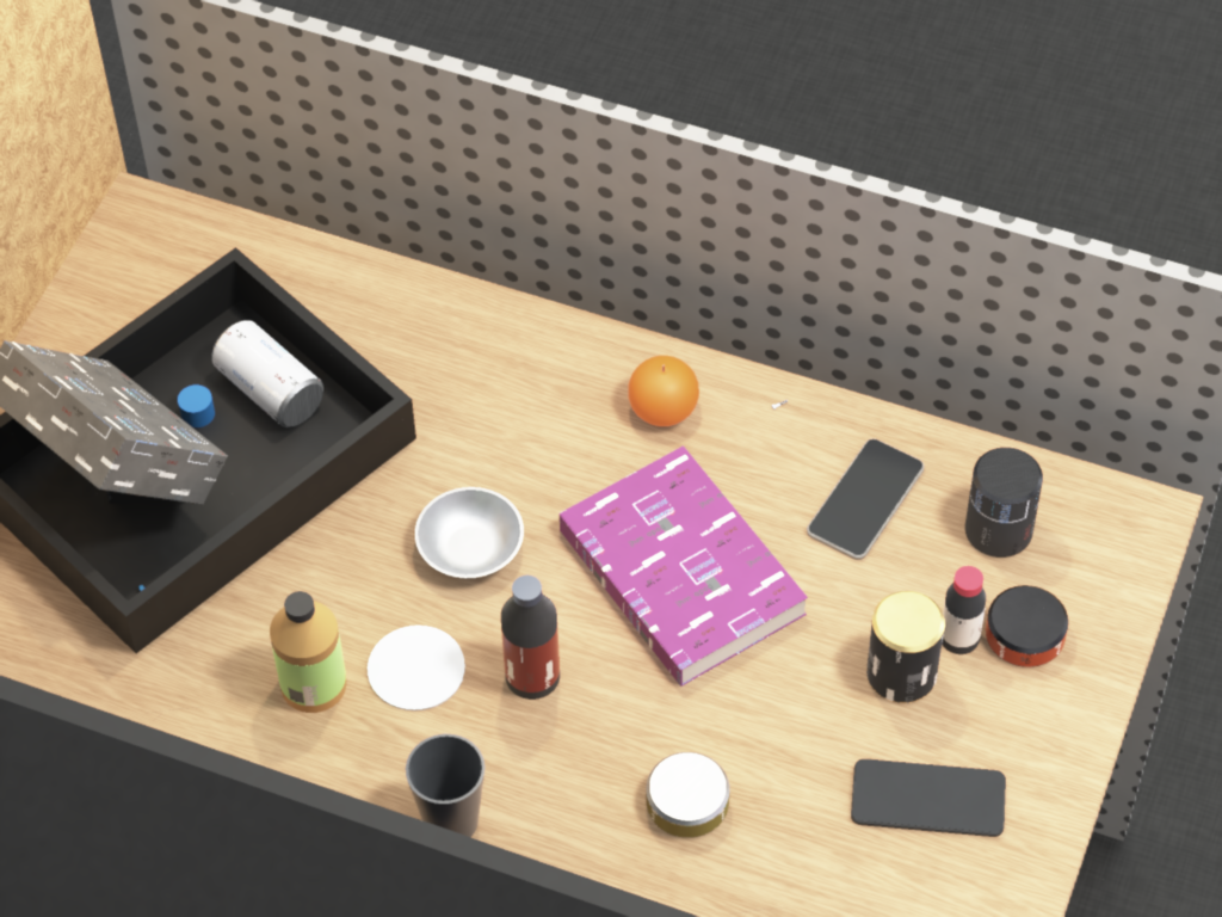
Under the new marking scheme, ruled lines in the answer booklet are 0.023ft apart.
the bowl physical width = 0.4ft
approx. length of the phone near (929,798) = 0.5ft
